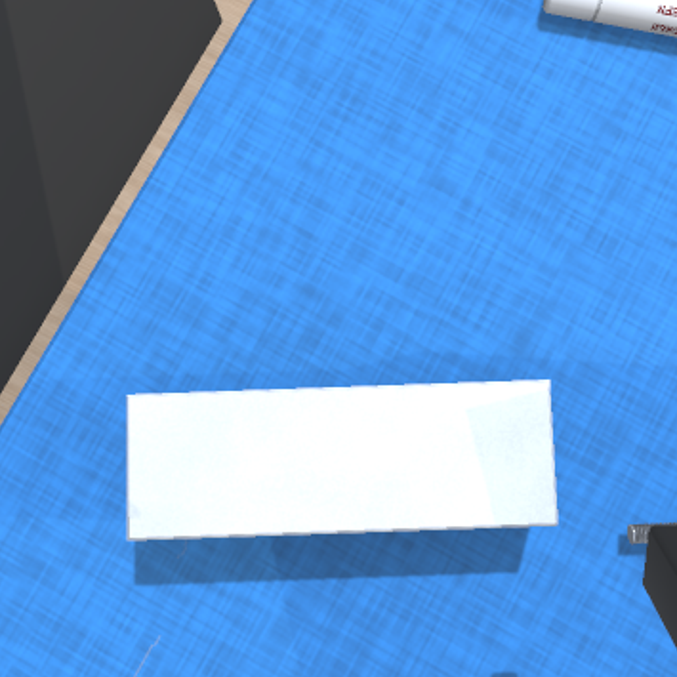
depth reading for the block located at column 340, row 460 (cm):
17
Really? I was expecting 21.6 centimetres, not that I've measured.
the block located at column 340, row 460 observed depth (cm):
17
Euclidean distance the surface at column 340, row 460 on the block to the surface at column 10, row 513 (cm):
9.3
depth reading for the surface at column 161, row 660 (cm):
19.4
